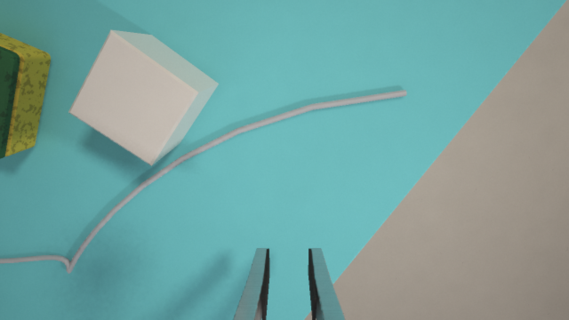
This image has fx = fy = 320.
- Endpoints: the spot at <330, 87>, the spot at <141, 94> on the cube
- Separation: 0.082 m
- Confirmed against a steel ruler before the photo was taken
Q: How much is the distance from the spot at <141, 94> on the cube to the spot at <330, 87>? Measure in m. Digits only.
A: 0.082
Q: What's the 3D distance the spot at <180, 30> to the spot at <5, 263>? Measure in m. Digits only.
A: 0.173
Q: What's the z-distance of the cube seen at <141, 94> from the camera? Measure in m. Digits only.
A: 0.118
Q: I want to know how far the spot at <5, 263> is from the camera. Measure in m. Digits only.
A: 0.188
